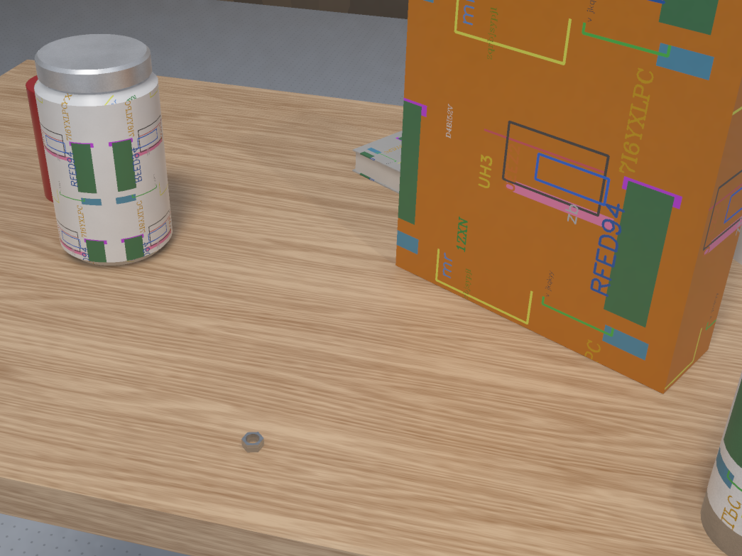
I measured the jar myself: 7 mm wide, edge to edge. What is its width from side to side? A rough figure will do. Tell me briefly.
It looks closer to 7 cm, so I'd double-check that 7 mm.
